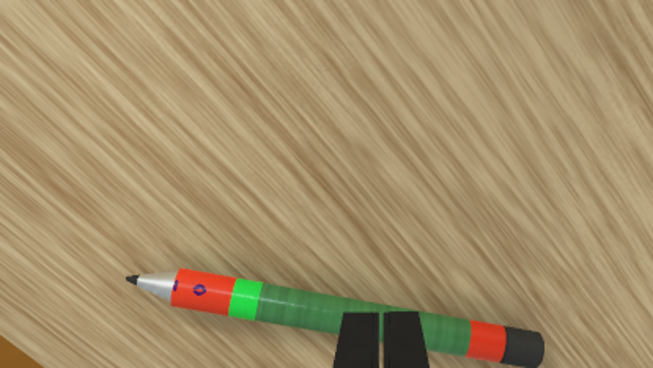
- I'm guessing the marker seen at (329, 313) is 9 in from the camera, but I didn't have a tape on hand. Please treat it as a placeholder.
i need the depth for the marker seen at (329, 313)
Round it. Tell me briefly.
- Roughly 8 in.
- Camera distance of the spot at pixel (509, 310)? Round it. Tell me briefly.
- Close to 8 in.
